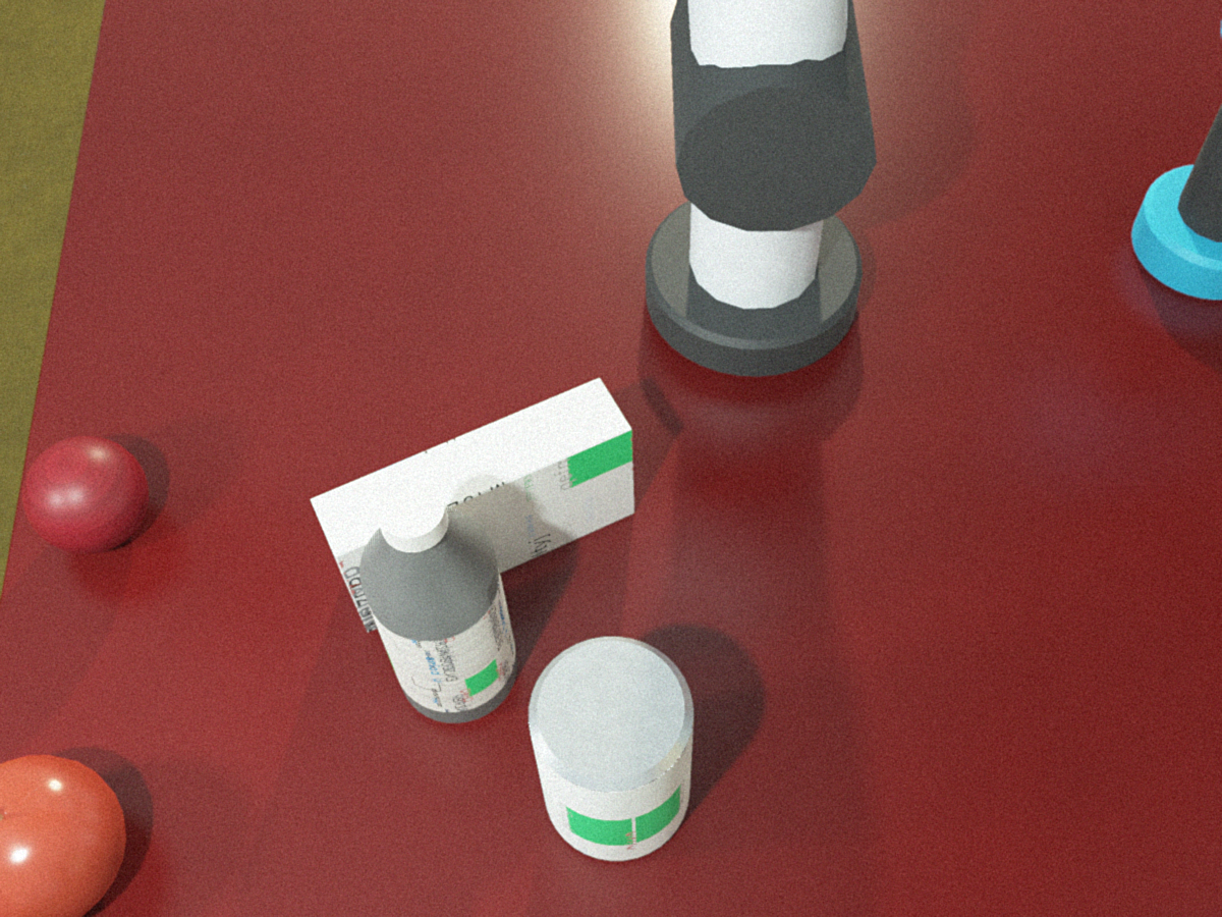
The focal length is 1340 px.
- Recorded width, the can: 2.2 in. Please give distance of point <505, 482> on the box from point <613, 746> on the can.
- Straight line: 5.2 in.
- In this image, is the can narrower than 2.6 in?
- Yep
